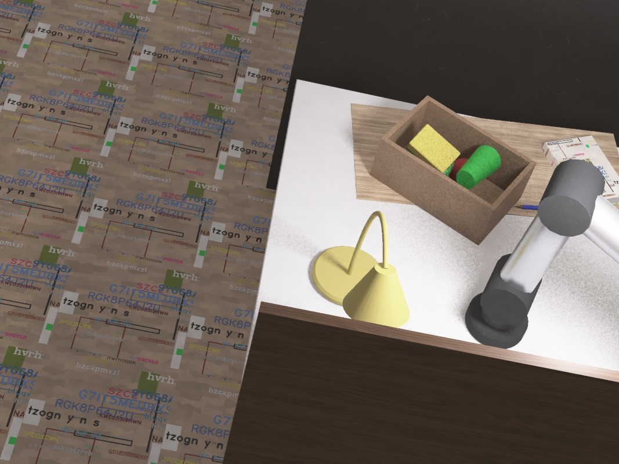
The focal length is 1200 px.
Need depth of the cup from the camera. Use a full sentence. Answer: The cup sits 2.67 m from the camera.
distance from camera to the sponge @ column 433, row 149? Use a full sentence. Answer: The depth of the sponge @ column 433, row 149 is 2.68 m.
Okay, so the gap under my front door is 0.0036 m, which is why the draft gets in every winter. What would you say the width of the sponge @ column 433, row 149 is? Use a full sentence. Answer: The true width of the sponge @ column 433, row 149 is 0.07 m.
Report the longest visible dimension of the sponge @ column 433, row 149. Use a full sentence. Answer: Along its longest axis, the sponge @ column 433, row 149 measures 0.1 m.
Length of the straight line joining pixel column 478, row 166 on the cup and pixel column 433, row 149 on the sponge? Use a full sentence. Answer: The direct distance between pixel column 478, row 166 on the cup and pixel column 433, row 149 on the sponge works out to 0.11 m.
